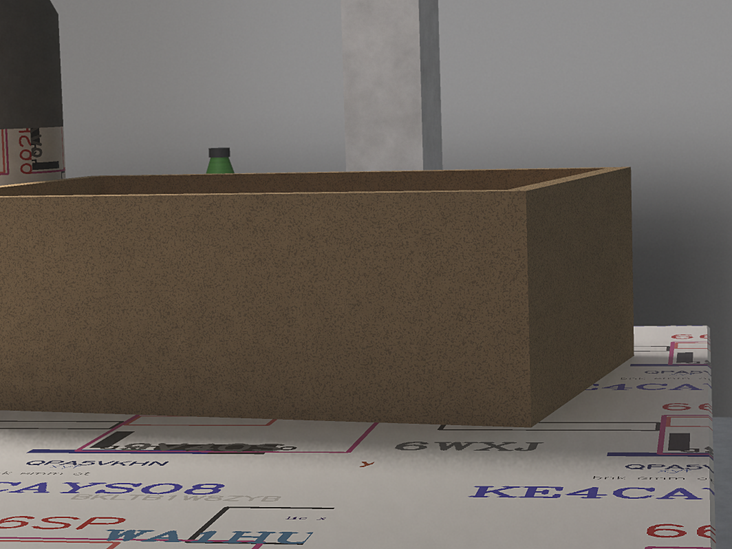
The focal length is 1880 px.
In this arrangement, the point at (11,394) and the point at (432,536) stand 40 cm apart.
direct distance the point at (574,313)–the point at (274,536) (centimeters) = 35.4
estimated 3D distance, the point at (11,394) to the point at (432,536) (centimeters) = 40
